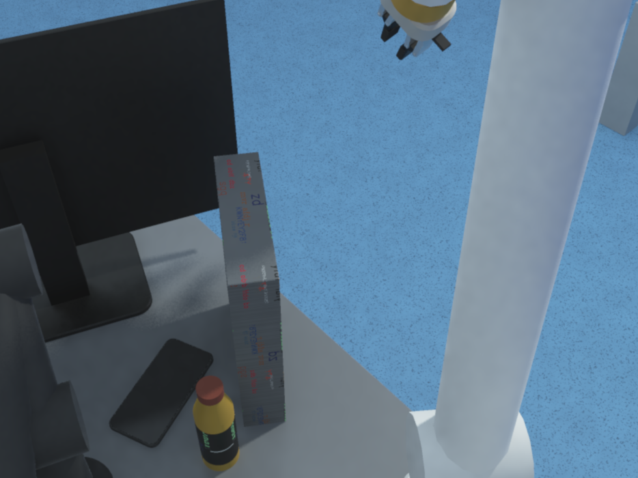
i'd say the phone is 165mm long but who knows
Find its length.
The longest visible dimension of the phone is 146mm.
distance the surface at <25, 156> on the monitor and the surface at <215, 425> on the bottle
Between the surface at <25, 156> on the monitor and the surface at <215, 425> on the bottle, the distance is 384mm.
